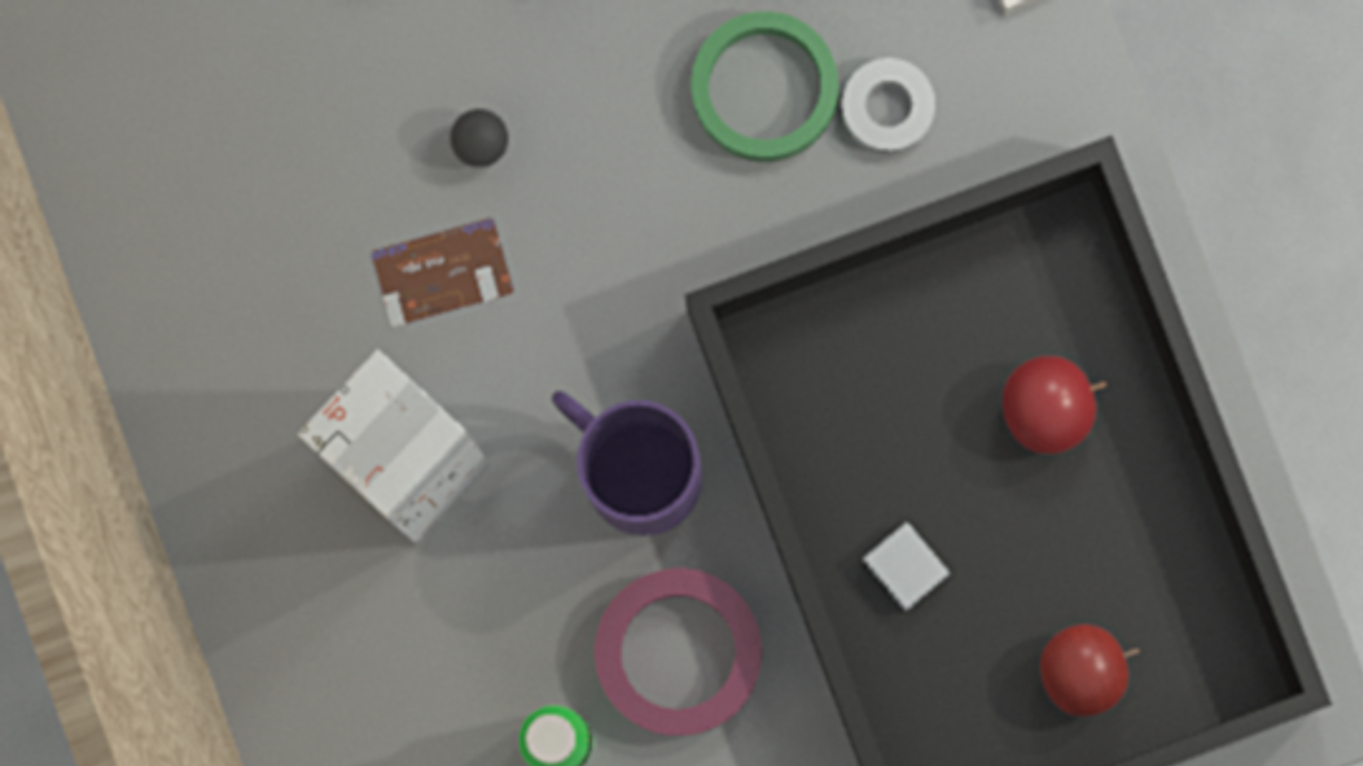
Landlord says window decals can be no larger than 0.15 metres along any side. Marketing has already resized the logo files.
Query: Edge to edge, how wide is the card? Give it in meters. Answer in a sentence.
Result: Width-wise, the card comes in at 0.05 metres.
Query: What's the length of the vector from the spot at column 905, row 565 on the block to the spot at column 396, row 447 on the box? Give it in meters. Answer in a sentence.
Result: Taking depth into account, the spot at column 905, row 565 on the block and the spot at column 396, row 447 on the box are 0.37 metres apart.
